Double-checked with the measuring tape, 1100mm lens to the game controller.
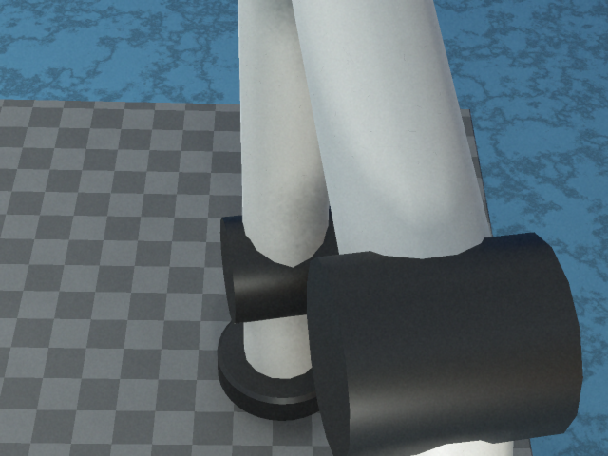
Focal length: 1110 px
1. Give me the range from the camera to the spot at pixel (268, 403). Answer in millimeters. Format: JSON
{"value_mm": 1043}
